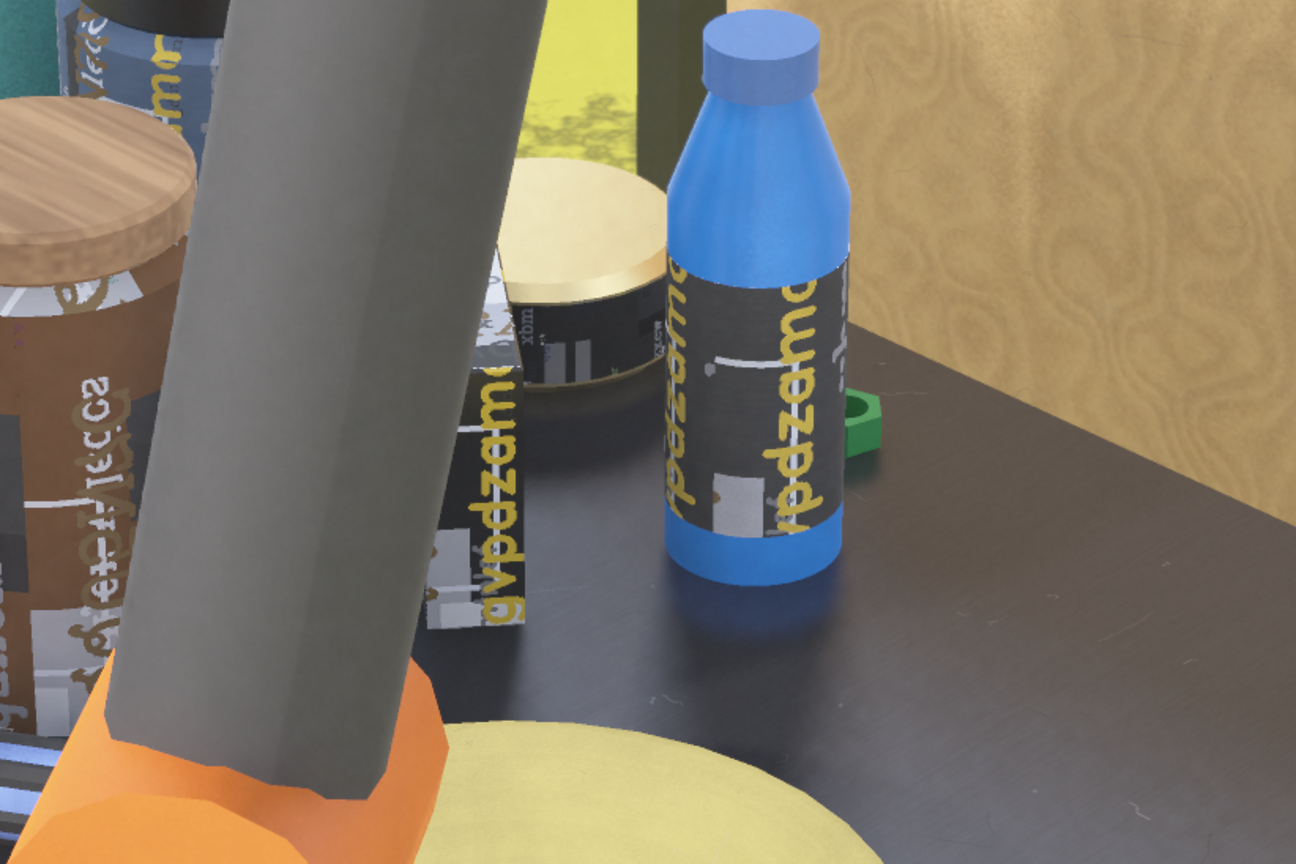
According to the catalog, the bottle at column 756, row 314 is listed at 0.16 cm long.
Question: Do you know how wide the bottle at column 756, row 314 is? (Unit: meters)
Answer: It's about 0.05 m across.

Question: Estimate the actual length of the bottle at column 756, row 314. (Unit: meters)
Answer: 0.16 cm can't be right. It looks like about 0.16 m.

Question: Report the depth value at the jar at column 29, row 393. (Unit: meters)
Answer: Depth: 1.35 m.

